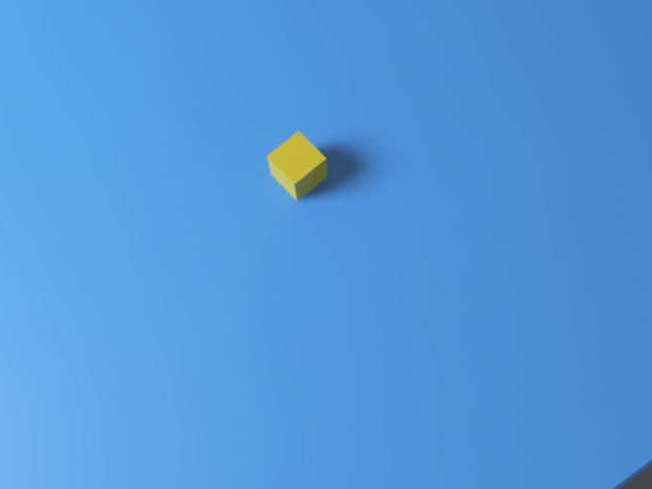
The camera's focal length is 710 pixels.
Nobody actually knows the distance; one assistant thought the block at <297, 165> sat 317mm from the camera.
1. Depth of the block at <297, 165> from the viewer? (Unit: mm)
370 mm
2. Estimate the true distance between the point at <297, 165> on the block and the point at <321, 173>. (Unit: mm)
17 mm
